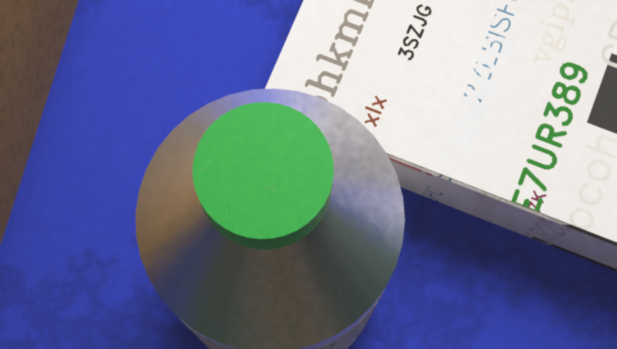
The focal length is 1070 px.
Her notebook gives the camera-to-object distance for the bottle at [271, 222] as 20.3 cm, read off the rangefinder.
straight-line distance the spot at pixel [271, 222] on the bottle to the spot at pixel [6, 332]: 17.1 cm
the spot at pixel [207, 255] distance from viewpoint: 22.6 cm
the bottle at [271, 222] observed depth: 20.3 cm
